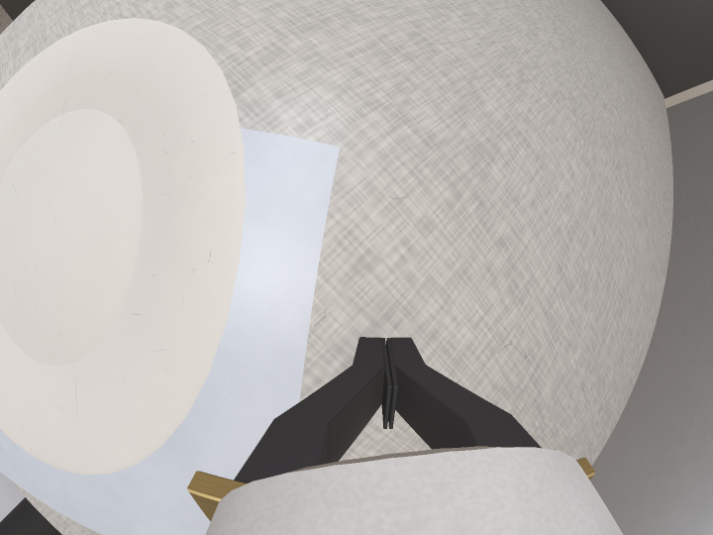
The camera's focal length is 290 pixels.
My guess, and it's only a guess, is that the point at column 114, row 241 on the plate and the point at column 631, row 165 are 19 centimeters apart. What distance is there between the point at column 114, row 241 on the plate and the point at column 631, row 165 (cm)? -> Around 46.5cm.
